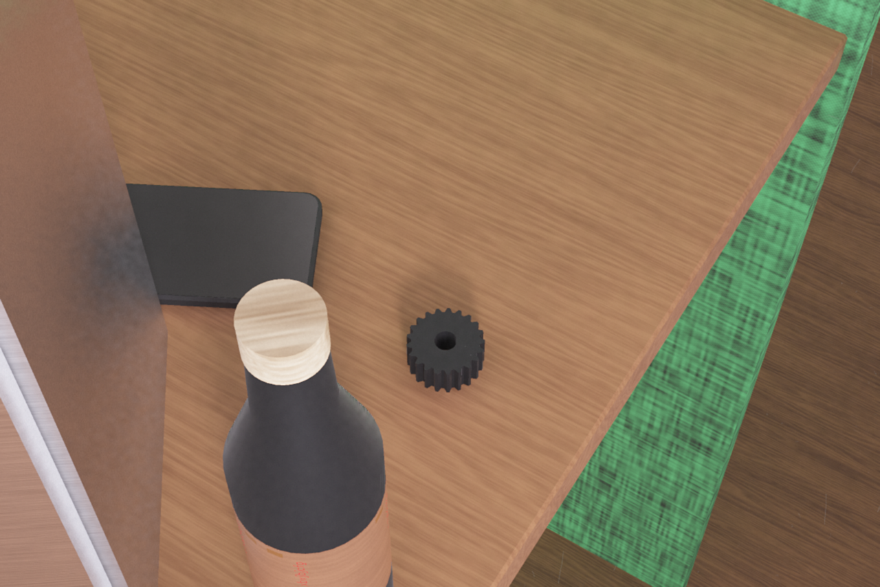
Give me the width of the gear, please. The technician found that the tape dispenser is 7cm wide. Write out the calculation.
Depth ≈ 72.3 cm
Edge pixels: (407, 350), (484, 350)
Span in the image = 484 - 407 = 77 px
Focal length ≈ 1490 px
Real span = depth × span in the image / focal length = 72.3 × 77 / 1490 = 3.7 cm
